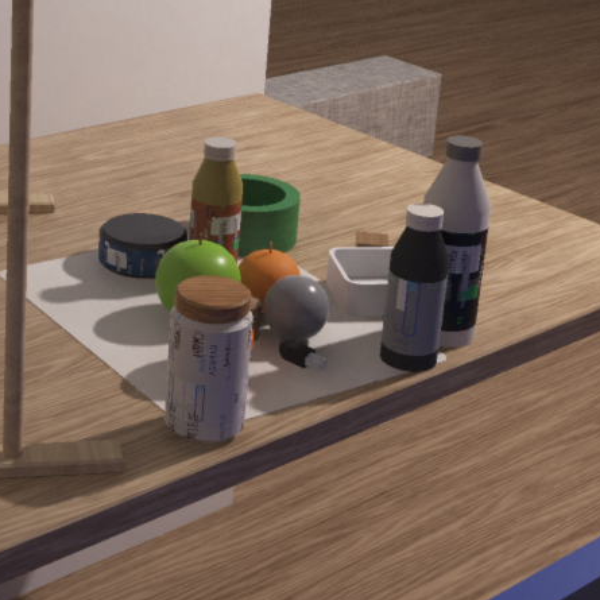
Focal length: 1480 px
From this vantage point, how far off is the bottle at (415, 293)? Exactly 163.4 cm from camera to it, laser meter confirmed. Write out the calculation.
Depth ~ 163.4 cm (as stated)
Answer: 163.4 cm
